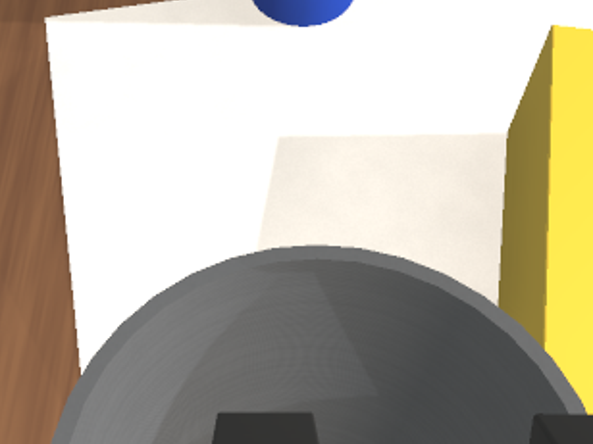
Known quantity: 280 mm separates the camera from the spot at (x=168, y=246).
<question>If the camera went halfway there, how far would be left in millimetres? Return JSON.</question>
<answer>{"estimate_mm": 140}</answer>
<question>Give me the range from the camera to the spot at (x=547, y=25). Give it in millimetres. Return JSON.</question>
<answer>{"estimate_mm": 338}</answer>
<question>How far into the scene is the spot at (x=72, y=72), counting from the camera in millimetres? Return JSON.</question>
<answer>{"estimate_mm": 317}</answer>
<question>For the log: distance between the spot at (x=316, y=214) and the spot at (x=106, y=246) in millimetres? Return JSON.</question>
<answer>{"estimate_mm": 68}</answer>
